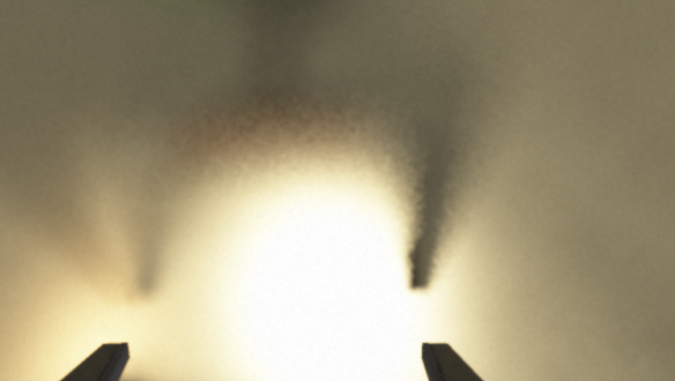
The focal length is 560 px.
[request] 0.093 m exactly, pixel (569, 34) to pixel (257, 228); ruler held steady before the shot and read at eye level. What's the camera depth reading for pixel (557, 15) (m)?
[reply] Measured from the camera, pixel (557, 15) is 0.141 m away.
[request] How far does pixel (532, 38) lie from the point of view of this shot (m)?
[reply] The camera sees pixel (532, 38) at a depth of 0.142 m.
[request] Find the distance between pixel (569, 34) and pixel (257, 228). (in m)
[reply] From pixel (569, 34) to pixel (257, 228) it is 0.093 m.
